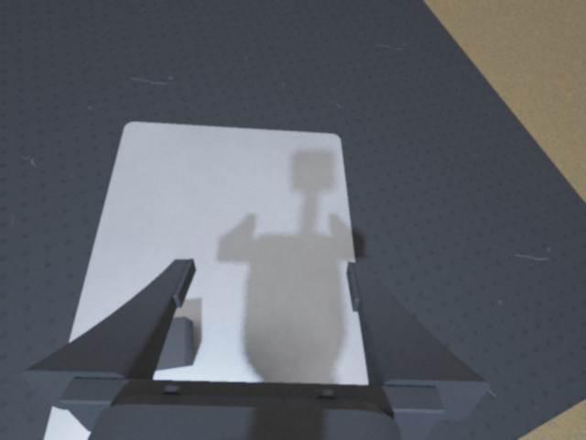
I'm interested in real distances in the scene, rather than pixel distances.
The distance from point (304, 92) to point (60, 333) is 12.6 inches.
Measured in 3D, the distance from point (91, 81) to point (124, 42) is 2.6 inches.
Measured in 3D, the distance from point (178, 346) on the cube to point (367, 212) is 7.8 inches.
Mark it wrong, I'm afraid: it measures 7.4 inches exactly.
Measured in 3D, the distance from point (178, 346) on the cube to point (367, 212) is 7.4 inches.
